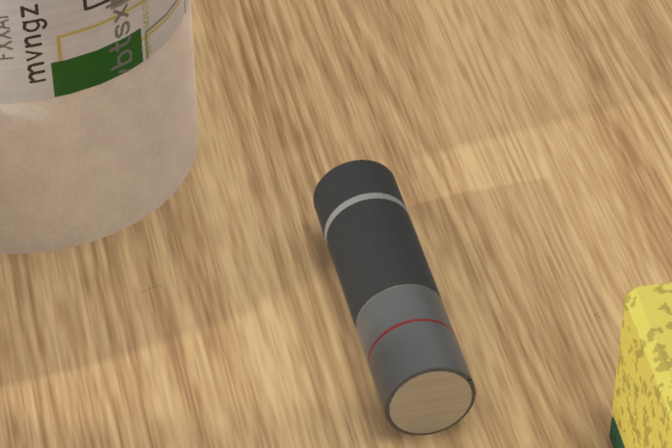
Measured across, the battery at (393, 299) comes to 18 mm.
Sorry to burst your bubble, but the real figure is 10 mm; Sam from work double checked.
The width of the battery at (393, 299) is 10 mm.
